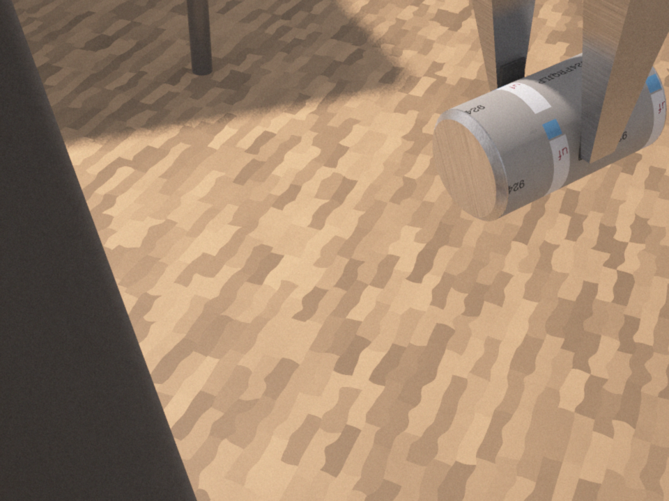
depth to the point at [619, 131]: 48.5cm.
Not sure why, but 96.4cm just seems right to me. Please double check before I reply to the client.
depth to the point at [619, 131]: 48.5cm.
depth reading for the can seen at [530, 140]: 48.4cm.
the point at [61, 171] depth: 18.2cm.
